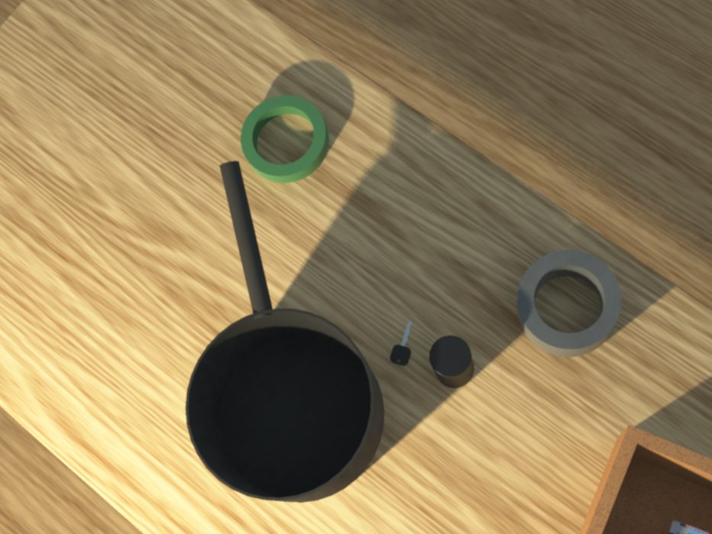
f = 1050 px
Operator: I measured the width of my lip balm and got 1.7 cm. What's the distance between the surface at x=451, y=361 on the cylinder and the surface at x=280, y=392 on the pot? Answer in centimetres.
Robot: Around 21.6 cm.
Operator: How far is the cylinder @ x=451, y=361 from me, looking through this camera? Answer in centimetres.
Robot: 110.6 cm or so.
